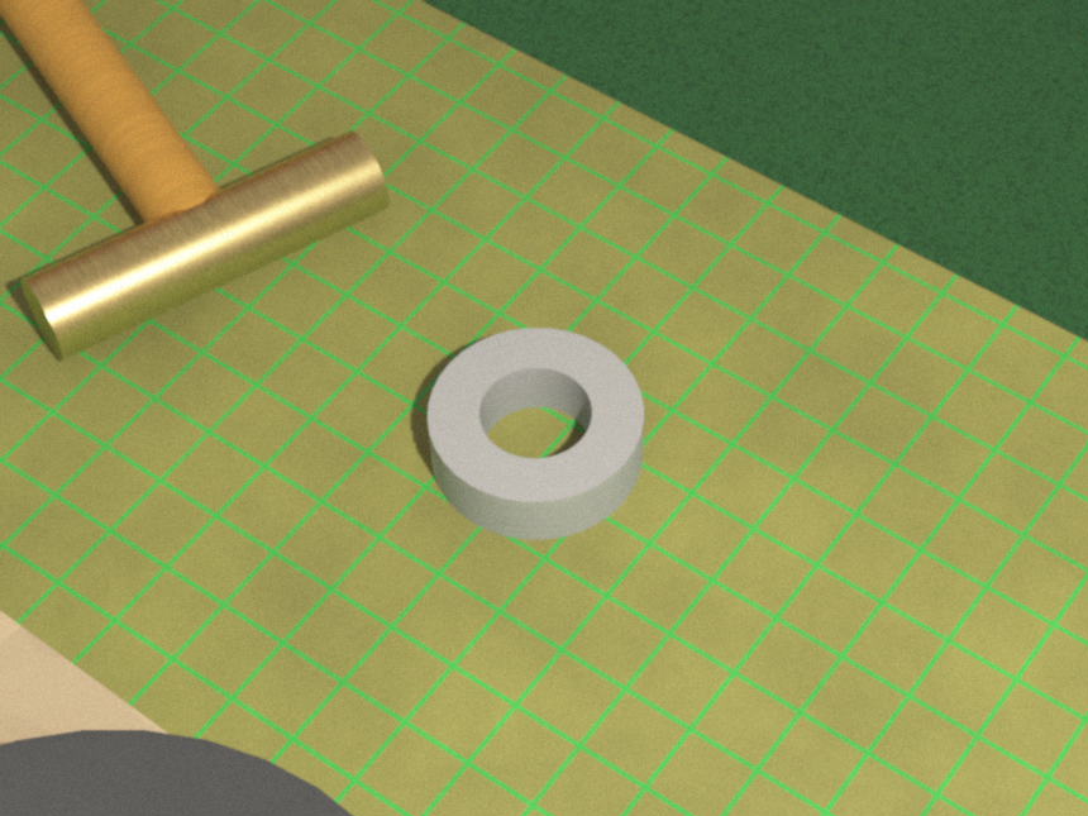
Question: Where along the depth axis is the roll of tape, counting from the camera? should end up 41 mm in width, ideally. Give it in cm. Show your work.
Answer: True span ≈ 6.0 cm
Opposite edges: (429, 433), (643, 433)
Apparent span = 643 - 429 = 214 px
Focal length ≈ 2220 px
Distance = focal length * true span / apparent span = 2220 * 6.0 / 214 = 62.2 cm
